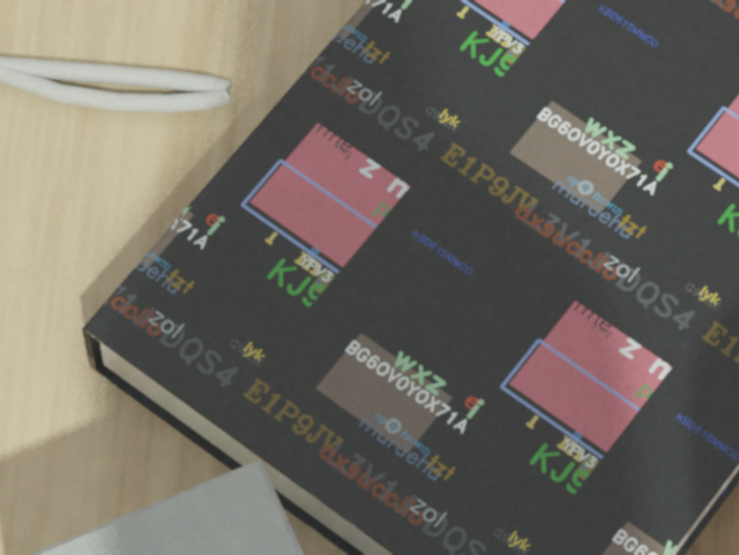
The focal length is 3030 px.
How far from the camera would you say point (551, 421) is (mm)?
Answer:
615
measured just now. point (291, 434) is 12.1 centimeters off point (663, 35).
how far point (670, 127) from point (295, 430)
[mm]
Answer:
105
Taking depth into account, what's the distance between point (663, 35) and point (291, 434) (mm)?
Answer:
121
